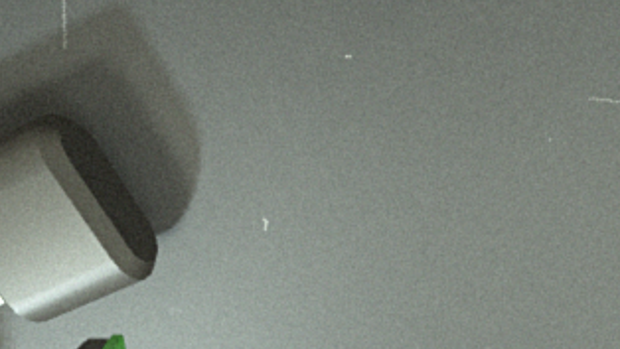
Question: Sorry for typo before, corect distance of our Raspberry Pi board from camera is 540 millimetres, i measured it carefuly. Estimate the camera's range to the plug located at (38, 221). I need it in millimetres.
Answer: approximately 144 millimetres

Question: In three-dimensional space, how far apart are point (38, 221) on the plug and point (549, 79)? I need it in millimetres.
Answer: approximately 103 millimetres

